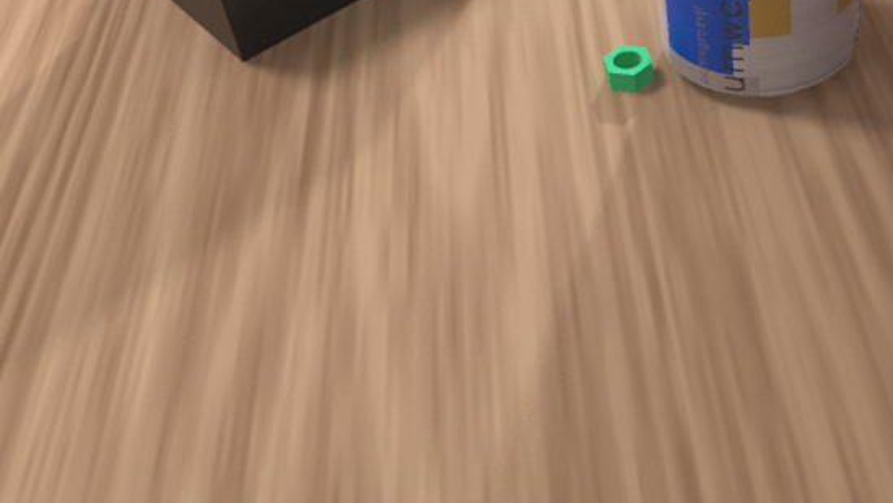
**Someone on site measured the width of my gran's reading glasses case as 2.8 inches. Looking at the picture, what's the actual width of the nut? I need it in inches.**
0.7 inches

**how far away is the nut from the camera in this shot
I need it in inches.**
17.8 inches

